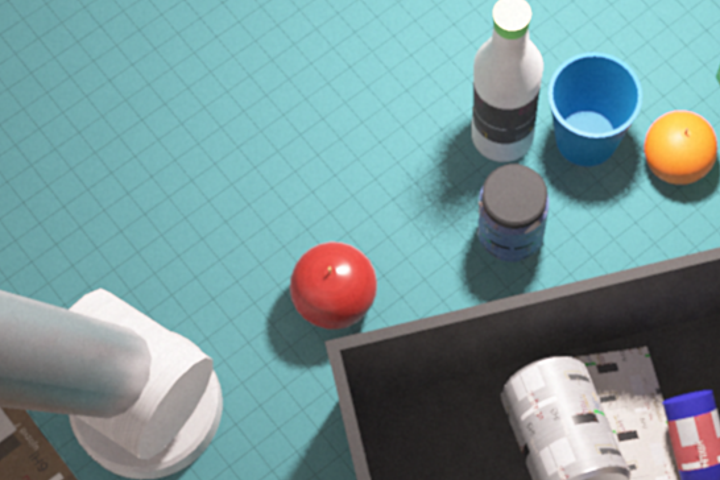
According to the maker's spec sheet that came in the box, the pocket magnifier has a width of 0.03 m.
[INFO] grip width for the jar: 0.06 m
